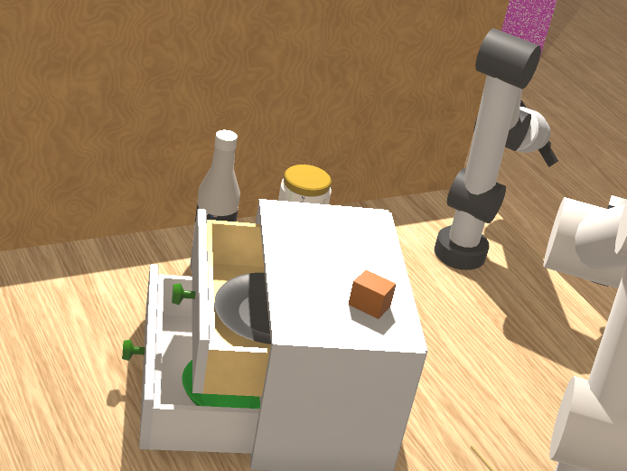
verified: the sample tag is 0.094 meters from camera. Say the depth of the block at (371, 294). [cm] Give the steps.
Real size ≈ 4.9 cm
Edges: (352, 285), (390, 302)
Size in the image = √((390 - 352)² + (302 - 285)²) = 42 px
Focal length ≈ 1100 px
Distance = focal length · real size / size in the image = 1100 · 4.9 / 42 = 128.3 cm
